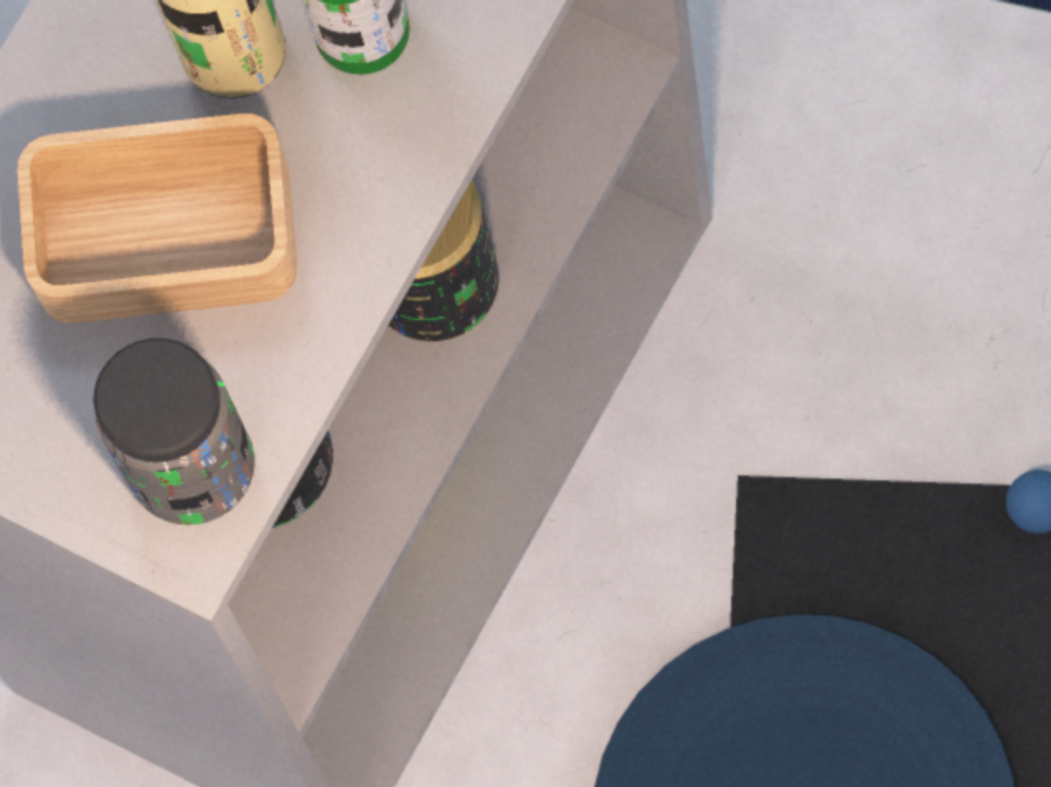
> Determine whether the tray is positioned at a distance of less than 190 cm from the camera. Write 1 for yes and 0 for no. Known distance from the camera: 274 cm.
0
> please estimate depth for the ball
Depth: 338 cm.
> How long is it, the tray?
17 cm.
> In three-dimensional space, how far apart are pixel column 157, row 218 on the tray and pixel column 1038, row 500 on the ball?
It comes to 89 cm.
